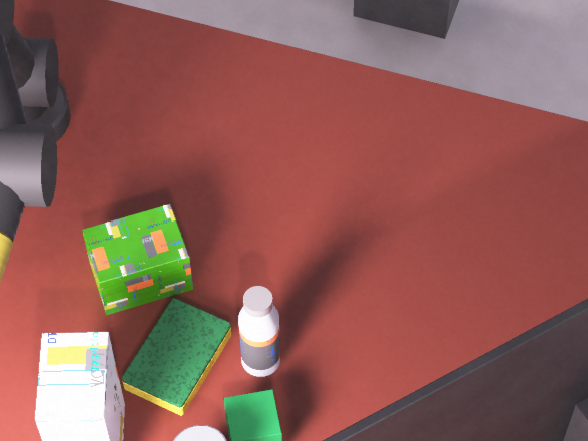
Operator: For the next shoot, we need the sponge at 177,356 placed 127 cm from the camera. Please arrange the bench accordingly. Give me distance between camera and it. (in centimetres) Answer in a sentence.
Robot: That's 157.1 cm.
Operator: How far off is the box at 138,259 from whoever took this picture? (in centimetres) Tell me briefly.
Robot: Roughly 158.7 cm from the viewpoint.
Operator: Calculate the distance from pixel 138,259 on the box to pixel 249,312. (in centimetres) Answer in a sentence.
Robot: It's about 16.7 cm.
